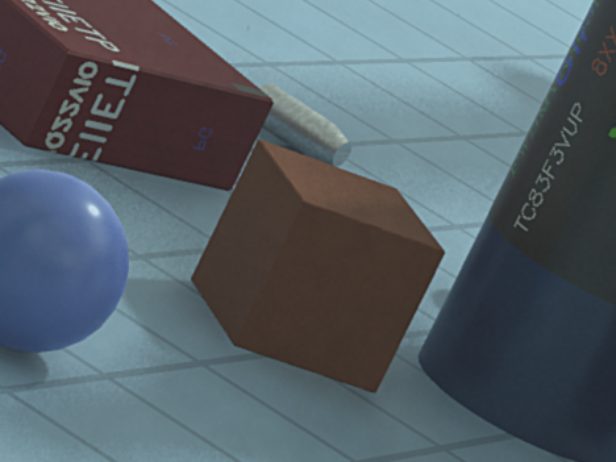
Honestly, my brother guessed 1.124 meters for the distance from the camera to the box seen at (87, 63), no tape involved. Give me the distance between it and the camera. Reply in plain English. The box seen at (87, 63) has a depth from the camera of 1.304 meters.
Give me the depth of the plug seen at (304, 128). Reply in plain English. The camera depth at the plug seen at (304, 128) is 1.417 meters.
